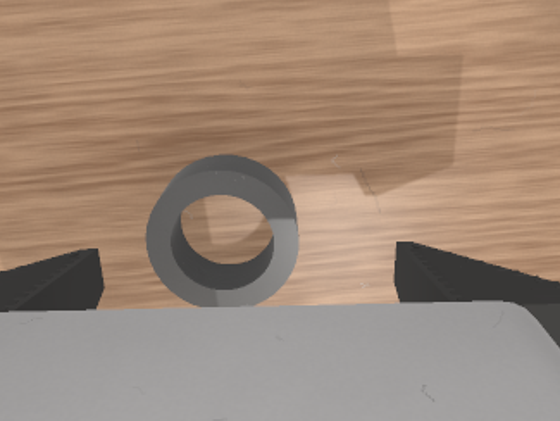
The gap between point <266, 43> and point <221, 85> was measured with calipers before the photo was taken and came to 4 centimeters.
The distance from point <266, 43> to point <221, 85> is 4 centimeters.
